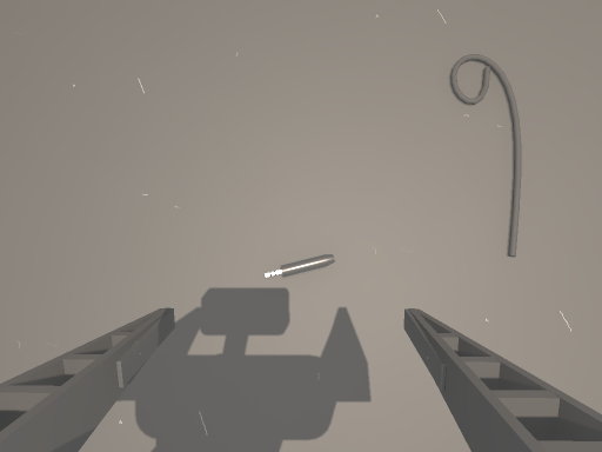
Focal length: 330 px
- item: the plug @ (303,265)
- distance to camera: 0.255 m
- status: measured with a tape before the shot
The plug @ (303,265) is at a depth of 0.255 m.
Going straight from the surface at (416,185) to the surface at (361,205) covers 0.049 m.
